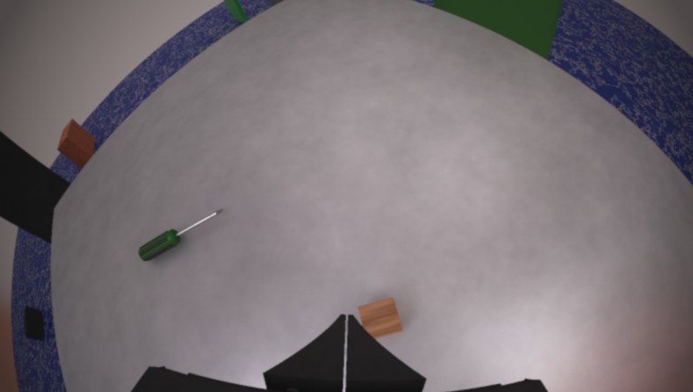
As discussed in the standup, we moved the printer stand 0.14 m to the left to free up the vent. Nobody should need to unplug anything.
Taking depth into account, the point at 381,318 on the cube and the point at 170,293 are 0.28 m apart.
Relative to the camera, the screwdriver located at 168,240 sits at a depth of 0.33 m.
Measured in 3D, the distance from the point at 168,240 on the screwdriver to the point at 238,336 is 0.17 m.
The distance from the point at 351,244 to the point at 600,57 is 2.48 m.
